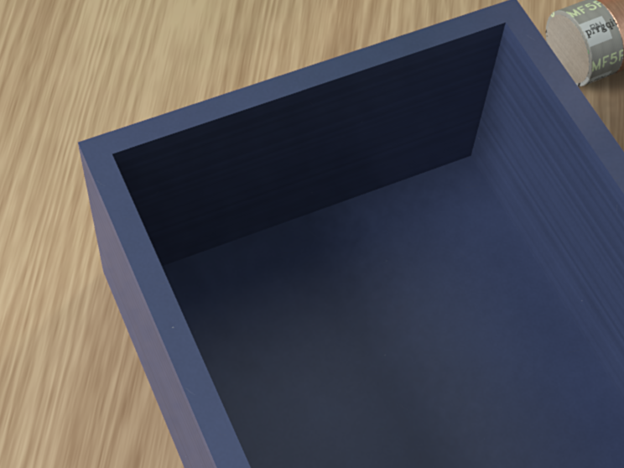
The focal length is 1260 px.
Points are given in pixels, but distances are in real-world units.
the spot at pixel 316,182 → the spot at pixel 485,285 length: 2.3 inches
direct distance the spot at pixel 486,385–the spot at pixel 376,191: 2.8 inches
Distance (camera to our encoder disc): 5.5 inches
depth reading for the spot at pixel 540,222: 14.6 inches
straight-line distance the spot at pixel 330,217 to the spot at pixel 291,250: 0.7 inches
